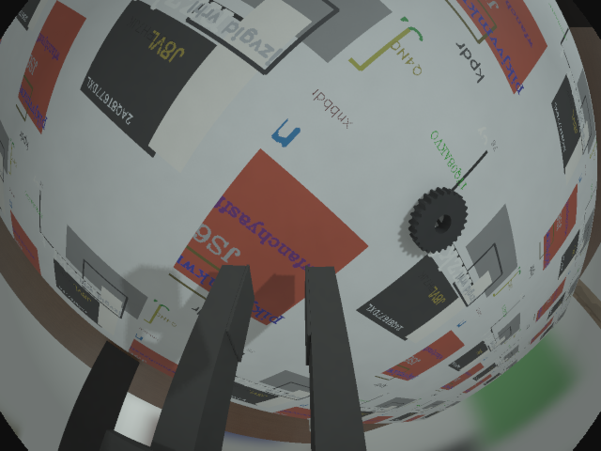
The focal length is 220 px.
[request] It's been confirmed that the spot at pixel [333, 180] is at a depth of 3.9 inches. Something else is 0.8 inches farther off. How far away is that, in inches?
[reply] 4.7 inches
